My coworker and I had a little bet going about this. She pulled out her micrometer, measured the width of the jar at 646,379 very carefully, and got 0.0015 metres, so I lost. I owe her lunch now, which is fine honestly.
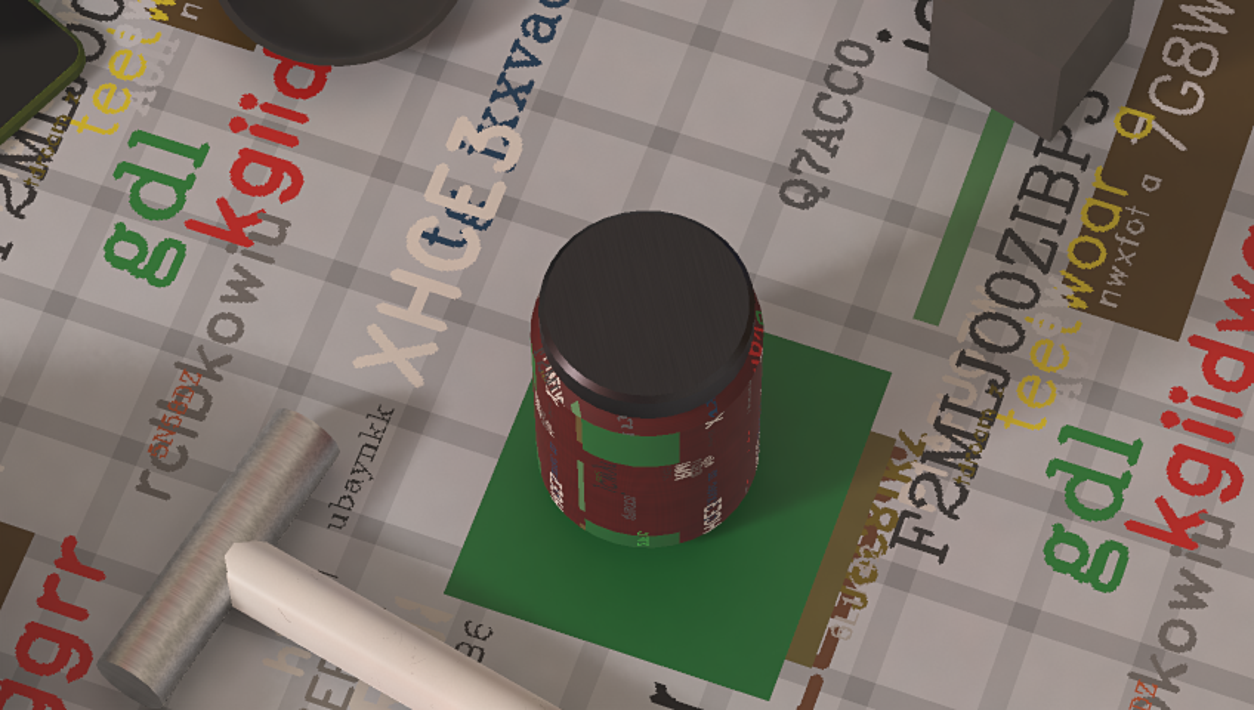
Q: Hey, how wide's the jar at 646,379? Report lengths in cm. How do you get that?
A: 0.0015 metres can't be right, so I'll go by the picture.
Distance ~ 160.6 cm
Opposite edges: (533, 378), (760, 378)
Size in the image = 760 - 533 = 227 px
Focal length ~ 4870 px
Physical size = distance * size in the image / focal length = 160.6 * 227 / 4870 = 7.5 cm
